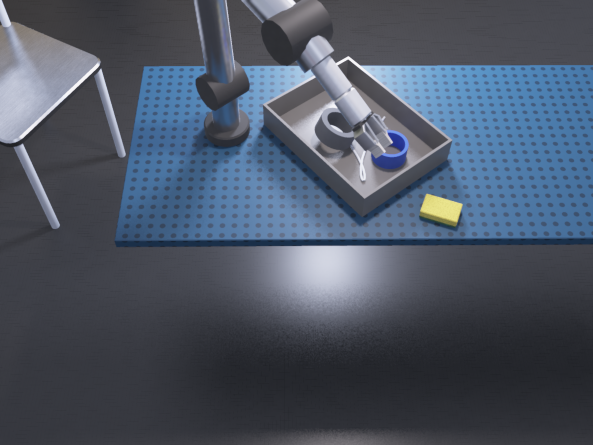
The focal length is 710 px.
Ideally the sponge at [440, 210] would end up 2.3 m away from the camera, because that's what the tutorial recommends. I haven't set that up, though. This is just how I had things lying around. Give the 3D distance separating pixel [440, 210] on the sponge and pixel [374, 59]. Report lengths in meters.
1.45

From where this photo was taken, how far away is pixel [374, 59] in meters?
3.01

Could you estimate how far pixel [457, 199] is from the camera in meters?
1.78

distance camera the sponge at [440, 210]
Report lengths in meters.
1.72

